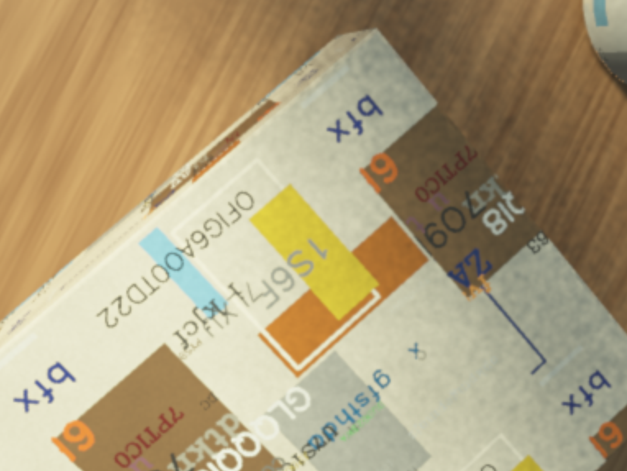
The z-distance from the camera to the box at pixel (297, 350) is 0.21 metres.
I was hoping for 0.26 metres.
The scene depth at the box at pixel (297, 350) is 0.21 metres.
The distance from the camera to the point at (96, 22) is 0.24 metres.
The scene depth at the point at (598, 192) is 0.27 metres.
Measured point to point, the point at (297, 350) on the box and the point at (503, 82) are 0.1 metres apart.
